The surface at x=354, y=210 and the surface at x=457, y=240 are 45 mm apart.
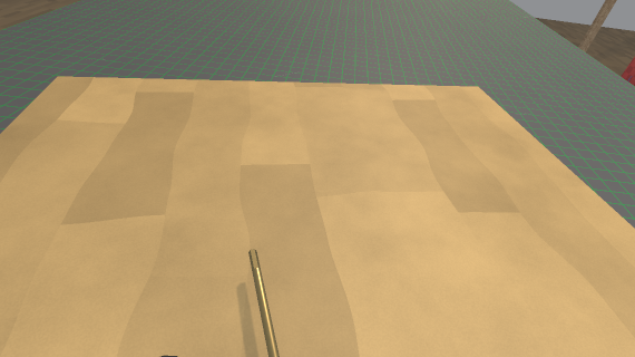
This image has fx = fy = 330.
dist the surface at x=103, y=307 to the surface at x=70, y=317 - 8 mm
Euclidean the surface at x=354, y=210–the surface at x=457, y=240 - 45 mm
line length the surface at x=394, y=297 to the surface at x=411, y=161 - 84 mm
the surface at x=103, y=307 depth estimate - 106 mm
